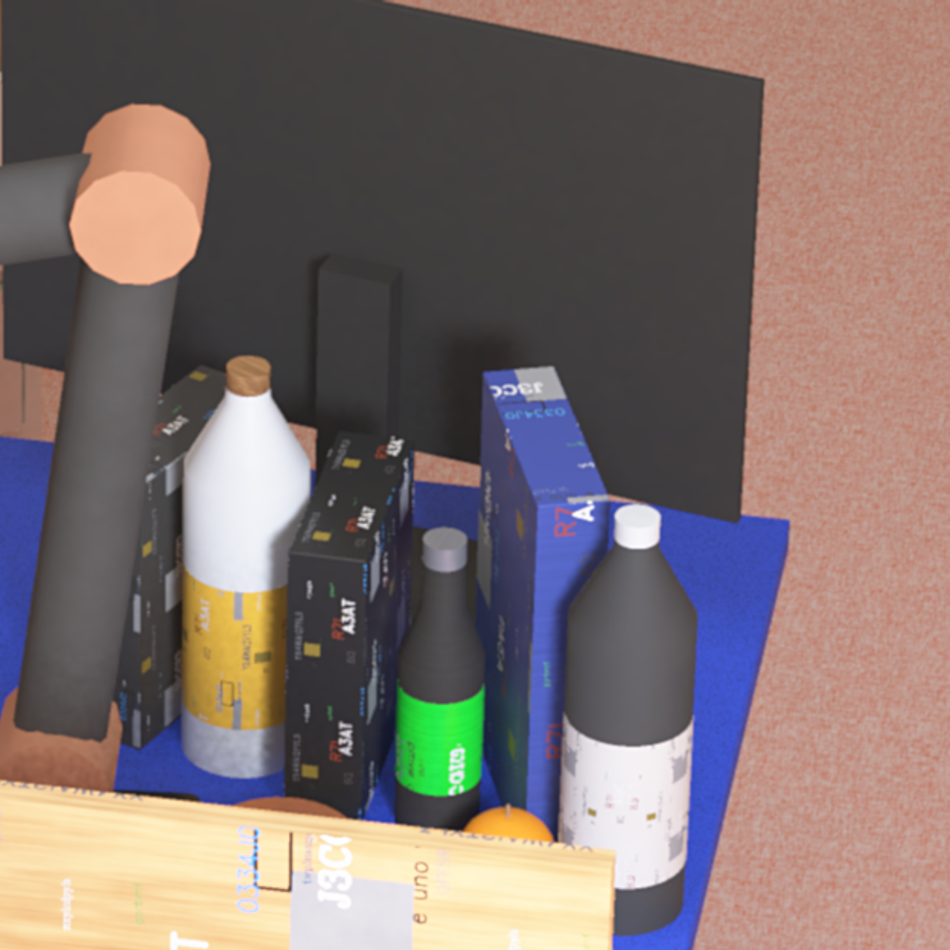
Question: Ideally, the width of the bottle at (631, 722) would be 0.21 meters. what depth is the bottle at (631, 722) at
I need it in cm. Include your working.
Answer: Actual size ≈ 8.7 cm
Opposite edges: (564, 717), (692, 723)
Size in pixels = √((692 − 564)² + (723 − 717)²) = 128 px
Focal length ≈ 7500 px
Distance from the camera = focal length × actual size / size in pixels = 7500 × 8.7 / 128 = 509.8 cm
